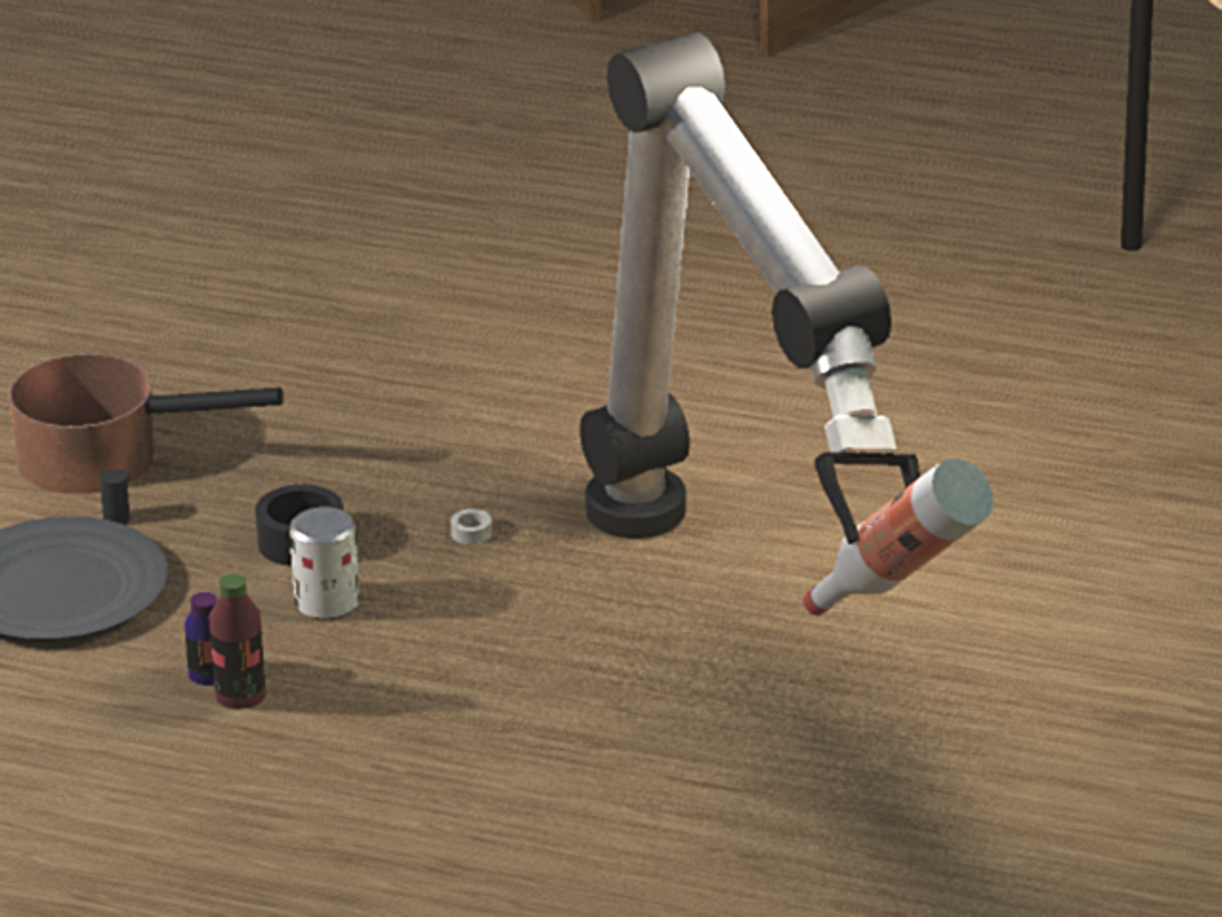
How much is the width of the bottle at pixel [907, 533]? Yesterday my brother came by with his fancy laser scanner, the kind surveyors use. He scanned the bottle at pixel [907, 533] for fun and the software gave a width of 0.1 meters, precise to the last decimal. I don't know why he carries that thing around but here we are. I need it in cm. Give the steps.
True size = 10.0 cm (from the question)
So the width is 10.0 cm.
